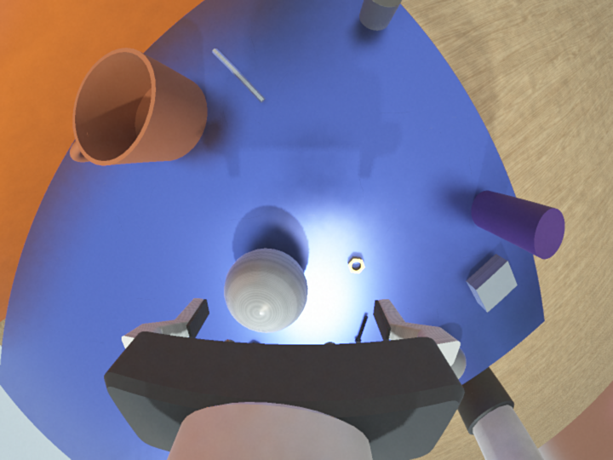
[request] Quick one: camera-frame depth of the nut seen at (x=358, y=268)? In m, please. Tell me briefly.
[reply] Roughly 0.229 m from the viewpoint.
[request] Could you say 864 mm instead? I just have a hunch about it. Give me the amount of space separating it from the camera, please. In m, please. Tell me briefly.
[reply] 0.229 m from the camera.
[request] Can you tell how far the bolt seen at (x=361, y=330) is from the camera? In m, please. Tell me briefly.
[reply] Maybe 0.244 m.
